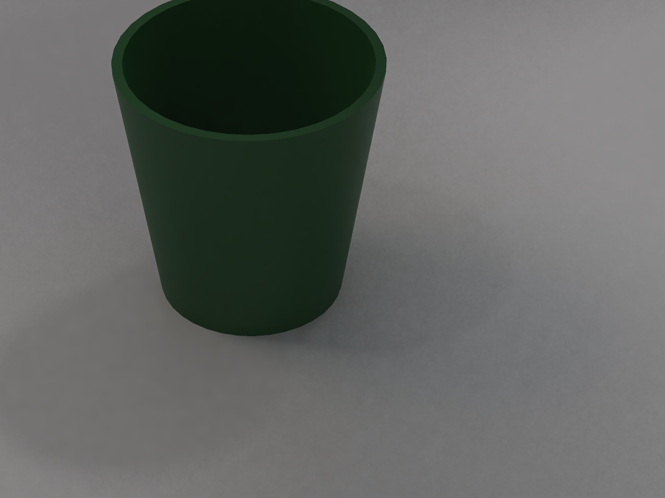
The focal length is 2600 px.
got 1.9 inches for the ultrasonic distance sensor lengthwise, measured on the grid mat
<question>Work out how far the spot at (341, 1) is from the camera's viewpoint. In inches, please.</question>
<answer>35.2</answer>
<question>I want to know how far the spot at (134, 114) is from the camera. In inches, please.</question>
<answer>28</answer>
